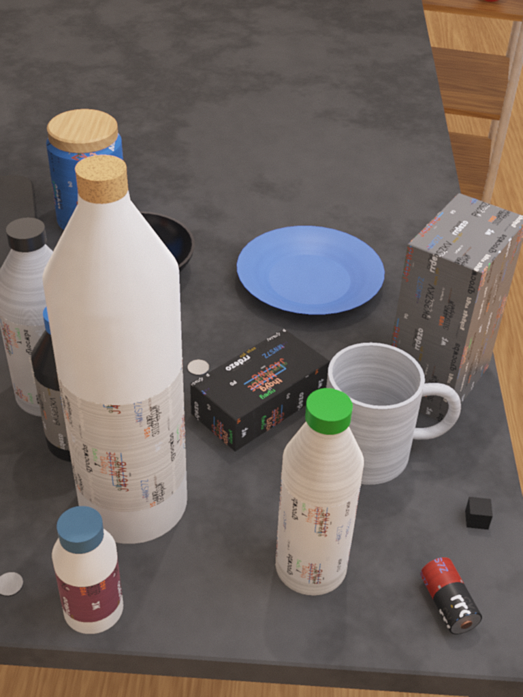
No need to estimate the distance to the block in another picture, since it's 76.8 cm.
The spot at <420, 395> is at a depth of 72.2 cm.
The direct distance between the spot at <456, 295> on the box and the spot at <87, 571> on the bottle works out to 35.8 cm.
